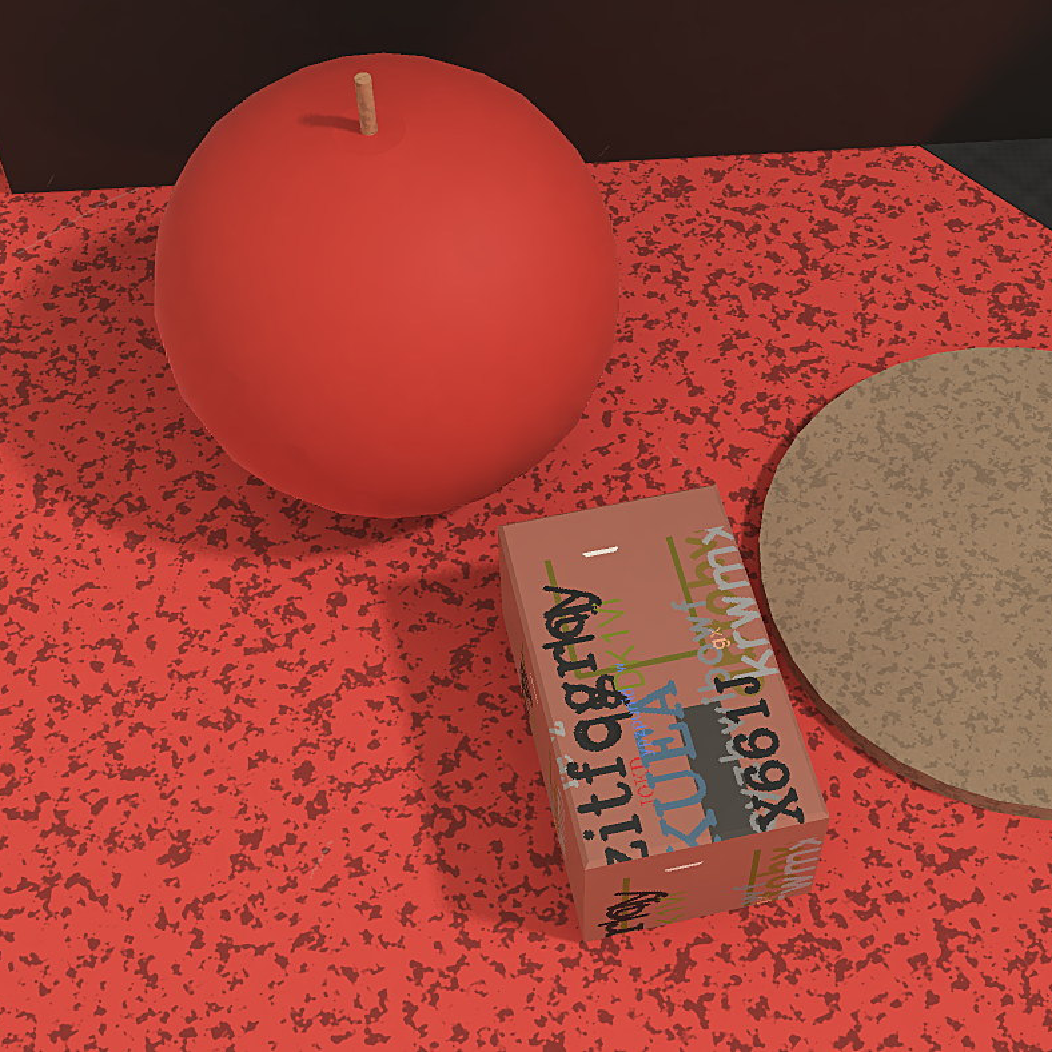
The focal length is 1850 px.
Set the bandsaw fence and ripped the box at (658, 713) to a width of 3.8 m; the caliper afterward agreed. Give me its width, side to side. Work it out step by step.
3.8 m can't be right, so I'll go by the picture.
Depth ≈ 27.6 cm
Edges: (535, 738), (781, 677)
Size in the image = √((781 − 535)² + (738 − 677)²) = 253 px
Physical size = depth × size in the image / focal length = 27.6 × 253 / 1850 = 3.8 cm
